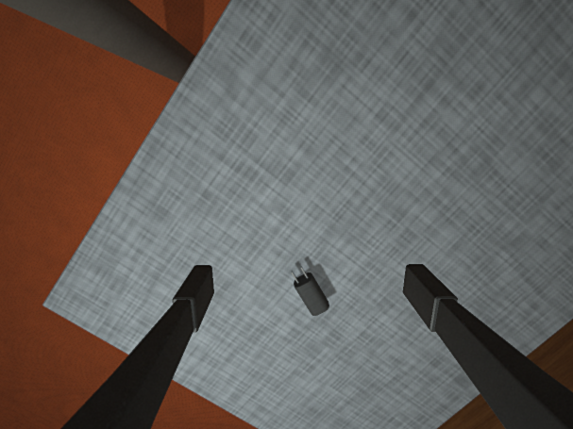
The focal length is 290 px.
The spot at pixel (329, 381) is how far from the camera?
around 15.9 in
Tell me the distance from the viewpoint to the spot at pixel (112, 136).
around 35 in
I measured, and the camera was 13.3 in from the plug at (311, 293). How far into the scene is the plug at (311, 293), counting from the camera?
13.3 in
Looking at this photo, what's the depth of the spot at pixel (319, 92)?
around 11.8 in
